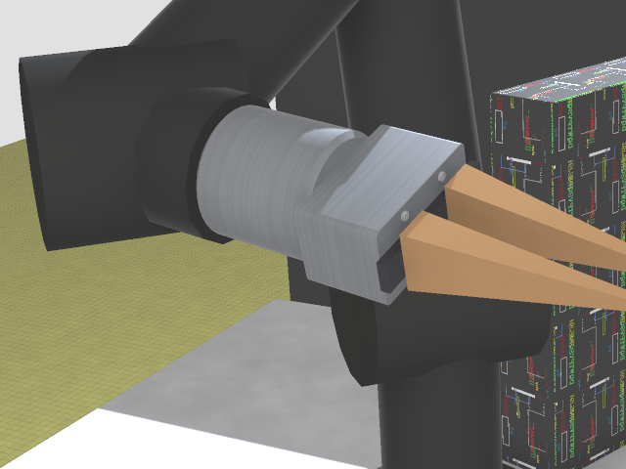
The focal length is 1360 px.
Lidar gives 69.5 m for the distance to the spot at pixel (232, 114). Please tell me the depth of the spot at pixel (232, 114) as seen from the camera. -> I think there's been a mix-up: it looks like 69.5 centimetres, not 69.5 m.
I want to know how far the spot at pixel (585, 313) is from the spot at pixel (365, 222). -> 41 centimetres
